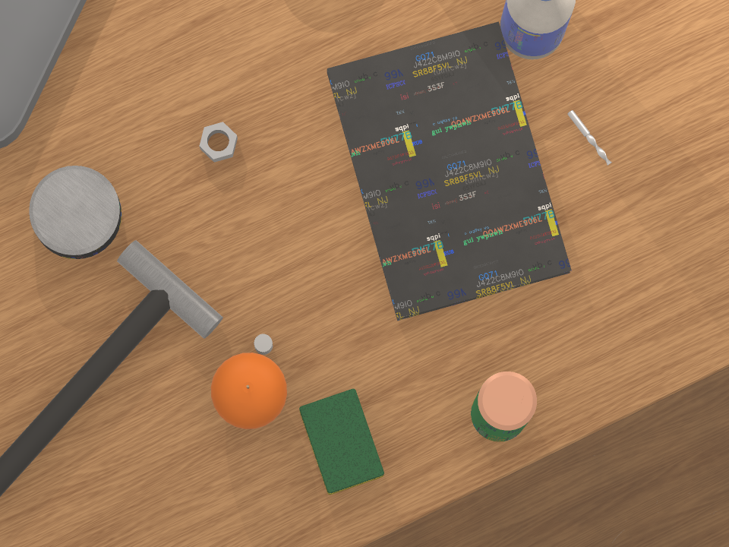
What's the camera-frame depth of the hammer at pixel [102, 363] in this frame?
approx. 2.68 metres

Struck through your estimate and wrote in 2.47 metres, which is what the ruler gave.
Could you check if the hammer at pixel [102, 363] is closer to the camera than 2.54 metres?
yes

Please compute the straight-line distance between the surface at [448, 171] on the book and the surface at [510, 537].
approx. 0.74 metres

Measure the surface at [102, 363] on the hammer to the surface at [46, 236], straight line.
approx. 0.12 metres

